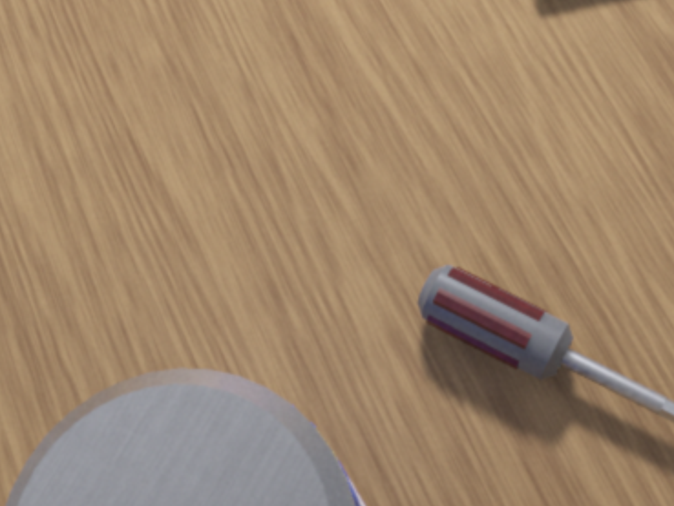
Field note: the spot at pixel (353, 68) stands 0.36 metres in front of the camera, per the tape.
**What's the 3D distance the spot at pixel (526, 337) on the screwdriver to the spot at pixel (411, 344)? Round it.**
Straight line: 0.04 metres.

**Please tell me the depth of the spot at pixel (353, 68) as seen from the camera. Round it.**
It's 0.36 metres.

